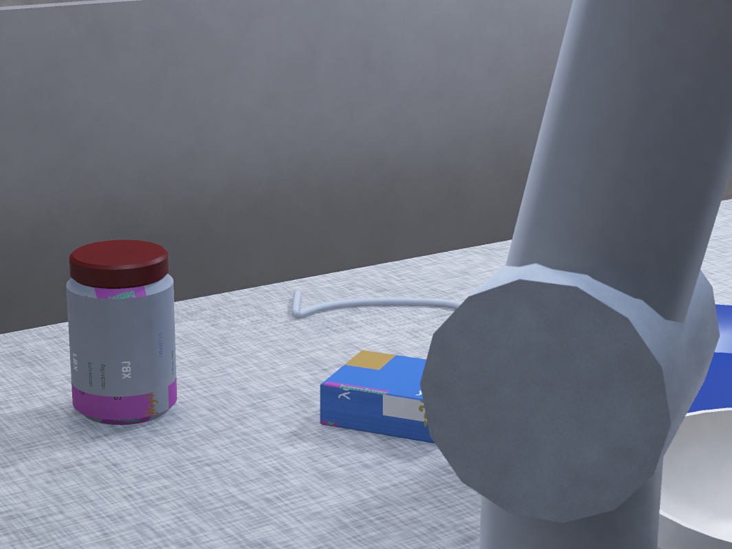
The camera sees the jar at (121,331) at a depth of 95 cm.
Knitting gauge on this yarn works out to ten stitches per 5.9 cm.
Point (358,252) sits 153 cm from the camera.
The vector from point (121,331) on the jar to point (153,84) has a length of 46 cm.
